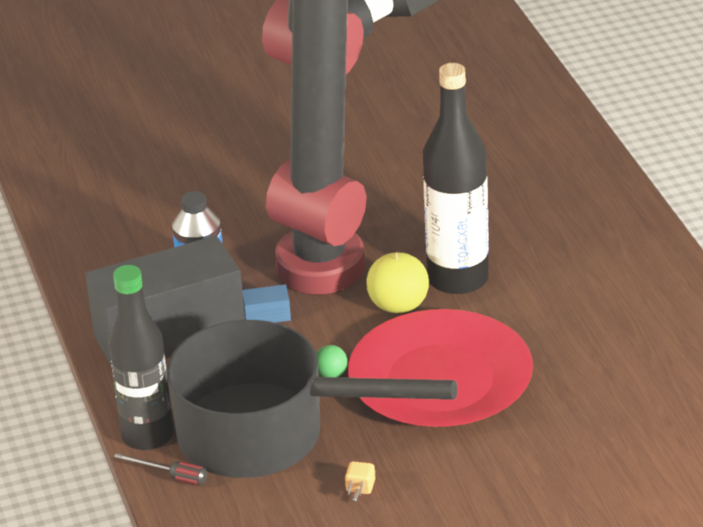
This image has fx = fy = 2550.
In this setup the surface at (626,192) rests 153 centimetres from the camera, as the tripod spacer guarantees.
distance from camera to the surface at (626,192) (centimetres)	153
